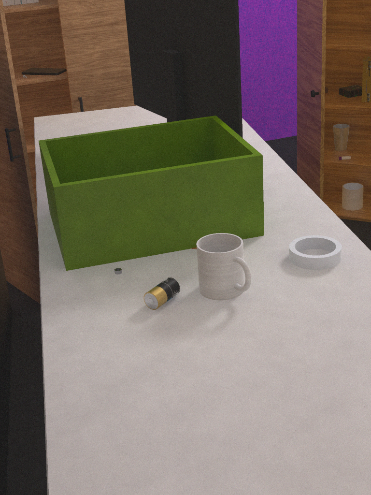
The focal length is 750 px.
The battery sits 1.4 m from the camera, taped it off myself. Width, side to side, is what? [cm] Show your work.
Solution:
Distance ≈ 140.0 cm, as given
Opposite edges: (156, 286), (167, 301)
Span in pixels = √((167 - 156)² + (301 - 286)²) = 19 px
Real span = distance × span in pixels / focal length = 140.0 × 19 / 750 = 3.5 cm
